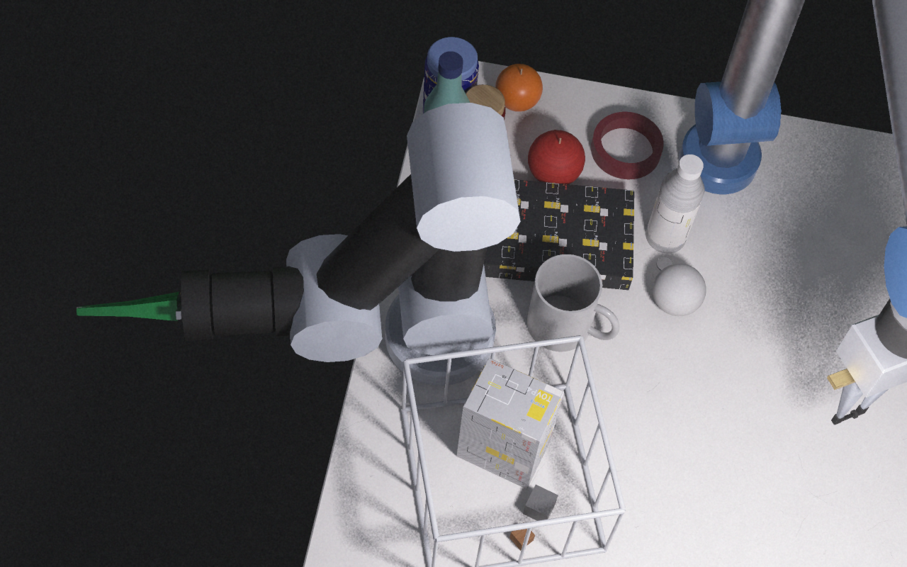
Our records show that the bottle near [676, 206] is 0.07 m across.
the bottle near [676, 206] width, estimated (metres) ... 0.07
